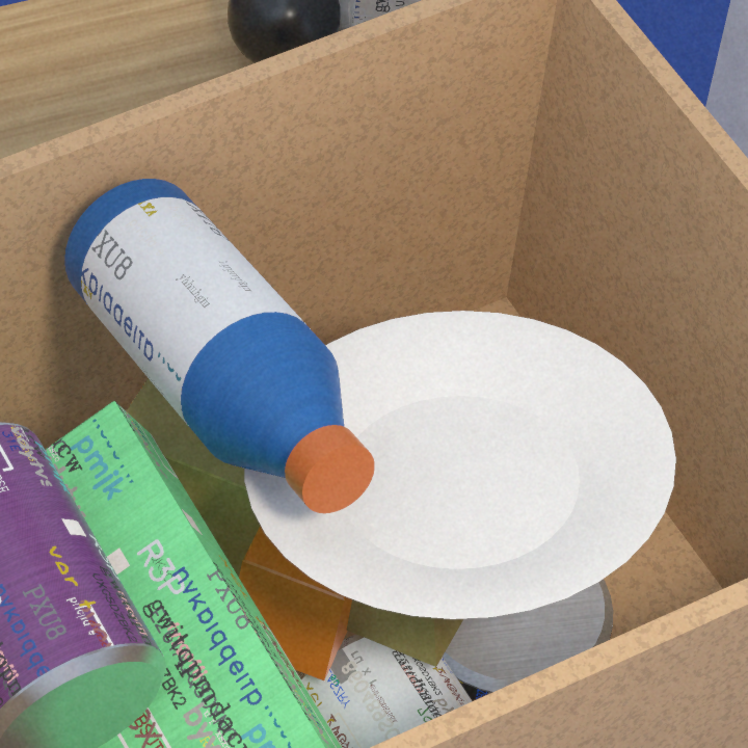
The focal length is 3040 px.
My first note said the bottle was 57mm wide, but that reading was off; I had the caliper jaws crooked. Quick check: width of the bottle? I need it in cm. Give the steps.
Distance ≈ 113.7 cm
Endpoints: (168, 402), (282, 299)
Span in the image = √((282 - 168)² + (402 - 299)²) = 154 px
True span = distance × span in the image / focal length = 113.7 × 154 / 3040 = 5.8 cm
